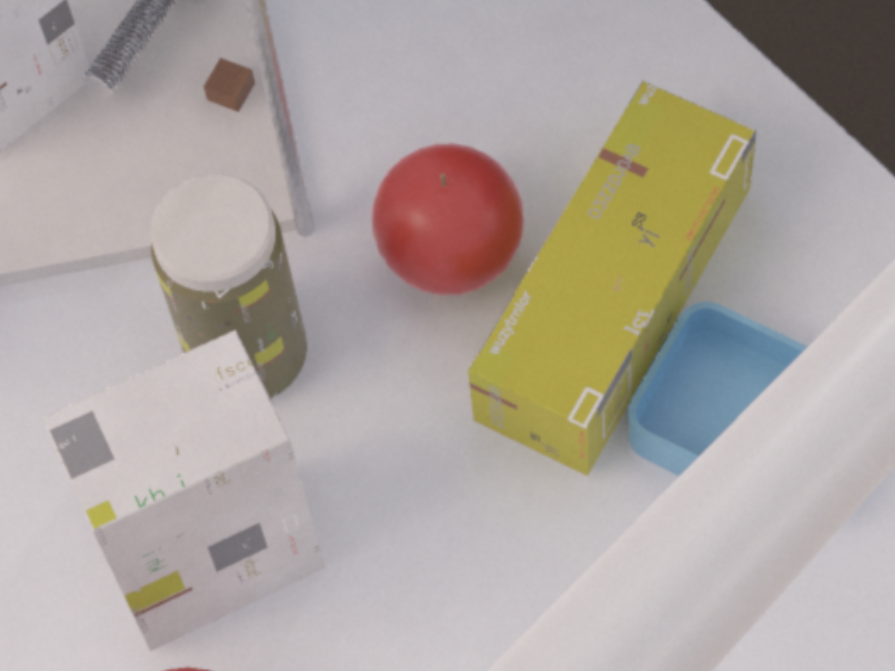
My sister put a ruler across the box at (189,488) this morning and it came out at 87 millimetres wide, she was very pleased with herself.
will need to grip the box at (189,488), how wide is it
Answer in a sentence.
The true width of the box at (189,488) is 87 millimetres.
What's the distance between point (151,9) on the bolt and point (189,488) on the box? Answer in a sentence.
In the real scene, point (151,9) on the bolt and point (189,488) on the box are separated by 331 millimetres, point to point.
